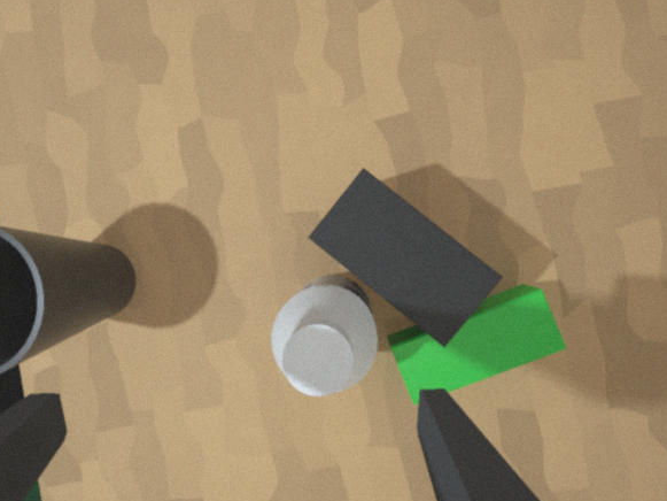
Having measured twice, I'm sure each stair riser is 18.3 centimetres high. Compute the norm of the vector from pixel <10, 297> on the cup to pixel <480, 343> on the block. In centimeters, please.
approximately 28.9 cm

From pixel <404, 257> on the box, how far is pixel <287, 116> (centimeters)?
approximately 14.2 cm

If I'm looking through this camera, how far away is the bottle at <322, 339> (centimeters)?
approximately 18 cm

